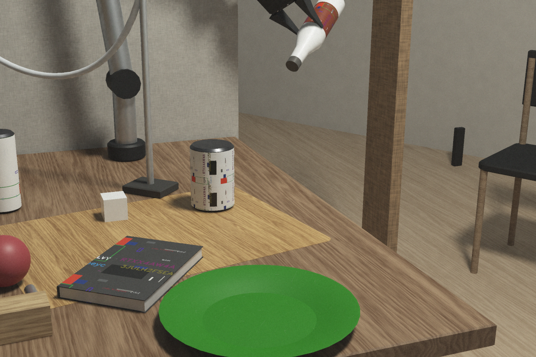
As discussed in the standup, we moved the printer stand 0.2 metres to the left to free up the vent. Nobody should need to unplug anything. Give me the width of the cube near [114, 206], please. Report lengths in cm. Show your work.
Distance ≈ 115.8 cm
Opposite edges: (101, 207), (127, 205)
Apparent span = √((127 - 101)² + (207 - 205)²) = 26 px
Focal length ≈ 720 px
Actual span = distance · apparent span / focal length = 115.8 · 26 / 720 = 4.2 cm
